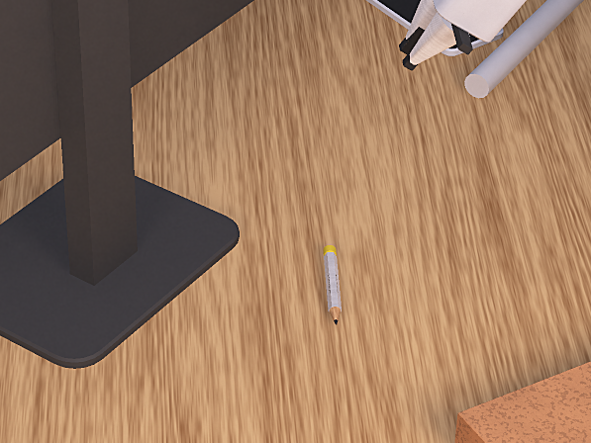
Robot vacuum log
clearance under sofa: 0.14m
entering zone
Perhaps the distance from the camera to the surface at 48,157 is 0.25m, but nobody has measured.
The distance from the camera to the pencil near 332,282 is 1.46m.
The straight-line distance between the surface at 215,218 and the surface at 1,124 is 0.26m.
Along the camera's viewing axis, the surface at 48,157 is 1.6m out.
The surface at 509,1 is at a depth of 1.25m.
